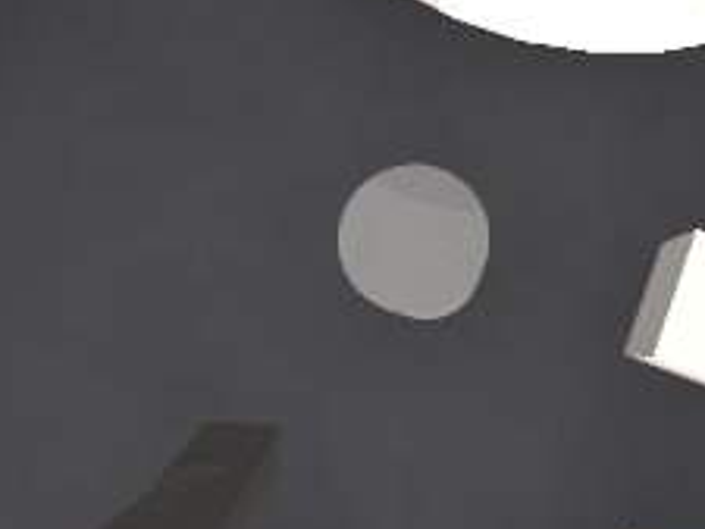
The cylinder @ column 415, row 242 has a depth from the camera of 12.5 centimeters.
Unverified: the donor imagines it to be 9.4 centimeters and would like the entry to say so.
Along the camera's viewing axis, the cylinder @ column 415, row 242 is 12.5 centimeters out.
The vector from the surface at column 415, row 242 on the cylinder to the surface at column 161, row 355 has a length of 8.1 centimeters.
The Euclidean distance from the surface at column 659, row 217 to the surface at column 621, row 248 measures 1.2 centimeters.
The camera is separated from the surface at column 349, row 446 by 17.7 centimeters.
